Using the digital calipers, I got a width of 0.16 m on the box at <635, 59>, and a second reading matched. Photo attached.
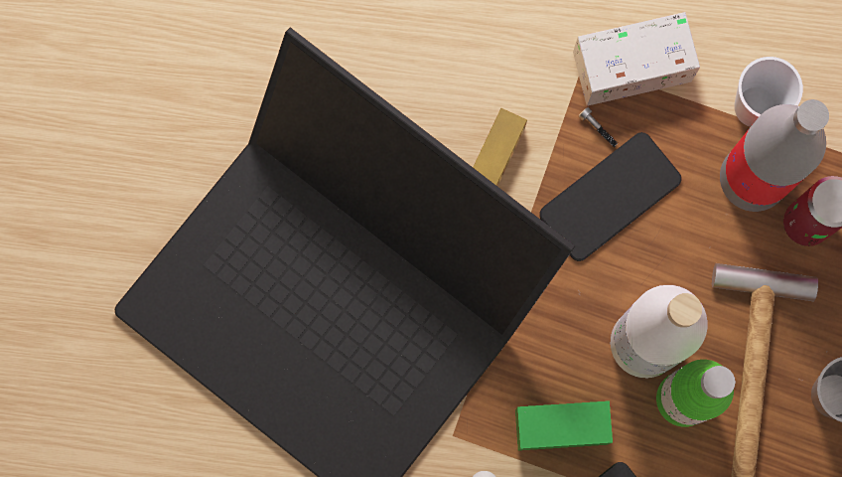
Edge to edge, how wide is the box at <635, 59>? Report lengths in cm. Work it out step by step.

Real size: about 16.0 cm (as stated)
There's nothing to calculate: the width is 16.0 cm.
